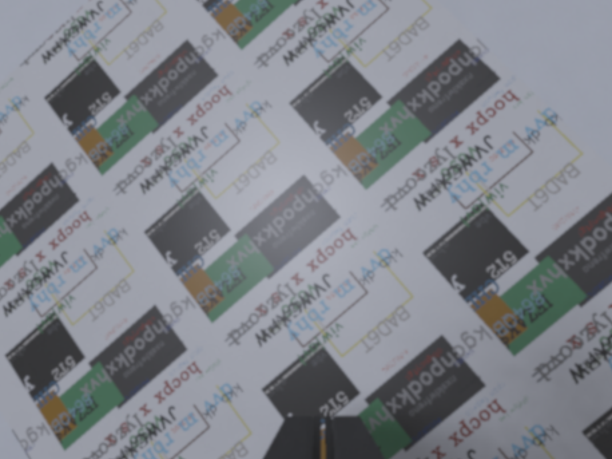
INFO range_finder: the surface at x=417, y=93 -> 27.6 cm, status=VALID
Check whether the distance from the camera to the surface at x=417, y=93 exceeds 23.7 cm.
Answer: yes
